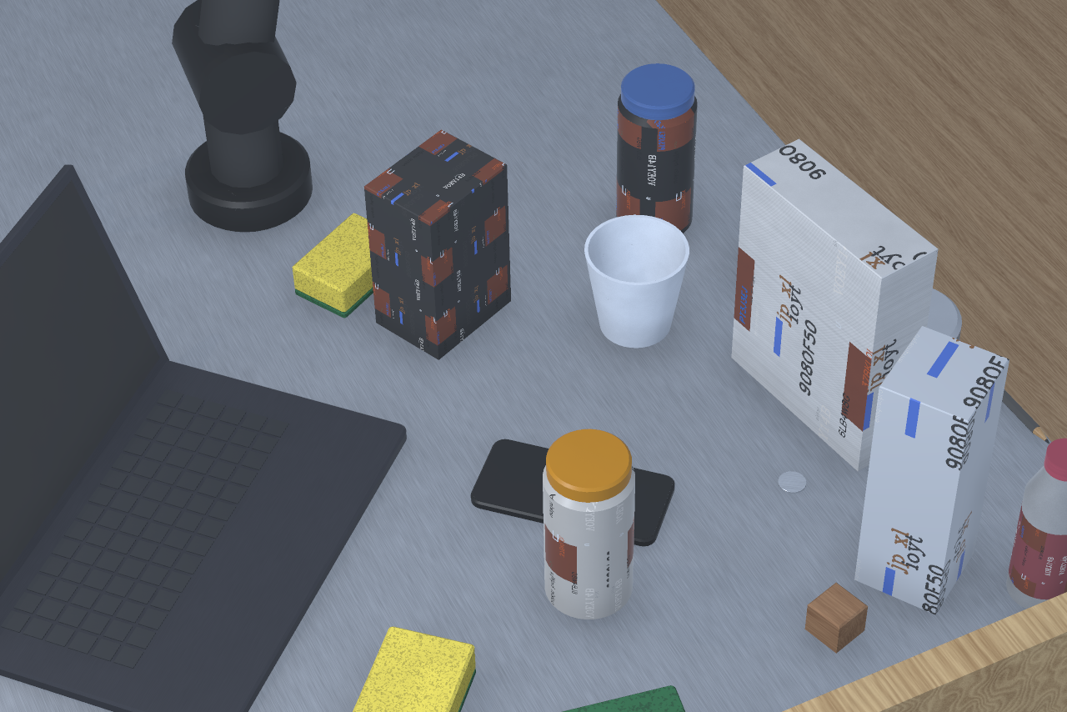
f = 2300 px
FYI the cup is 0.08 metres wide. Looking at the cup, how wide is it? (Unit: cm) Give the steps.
True size ≈ 8.0 cm (your figure)
There's nothing to calculate: the width is 8.0 cm.
